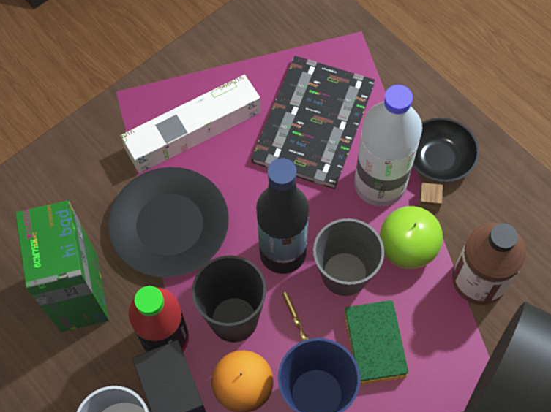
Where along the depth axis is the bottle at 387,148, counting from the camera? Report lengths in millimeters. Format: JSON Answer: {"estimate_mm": 1044}
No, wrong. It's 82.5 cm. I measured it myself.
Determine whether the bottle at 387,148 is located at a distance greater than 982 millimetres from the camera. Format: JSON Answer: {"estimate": false}
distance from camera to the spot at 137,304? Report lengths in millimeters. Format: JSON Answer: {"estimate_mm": 772}
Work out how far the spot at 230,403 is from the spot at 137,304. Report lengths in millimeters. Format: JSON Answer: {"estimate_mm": 129}
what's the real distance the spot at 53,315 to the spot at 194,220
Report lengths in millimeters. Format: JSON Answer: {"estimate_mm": 175}
